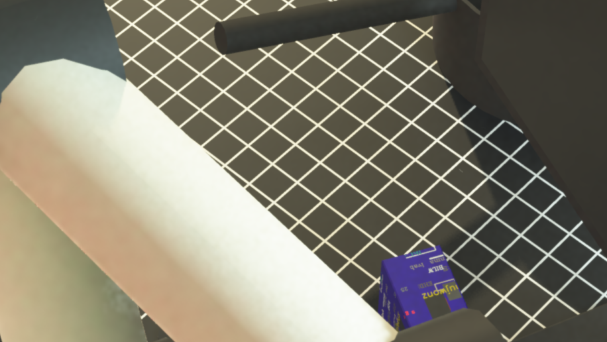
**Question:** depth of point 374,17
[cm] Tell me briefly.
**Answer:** Maybe 123.8 cm.

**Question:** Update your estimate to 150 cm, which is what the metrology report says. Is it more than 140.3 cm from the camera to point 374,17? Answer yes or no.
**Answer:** Yes.

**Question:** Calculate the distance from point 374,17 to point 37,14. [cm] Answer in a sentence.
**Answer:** I get 50.4 cm.

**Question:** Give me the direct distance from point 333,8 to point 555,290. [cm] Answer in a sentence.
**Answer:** It comes to 28.4 cm.

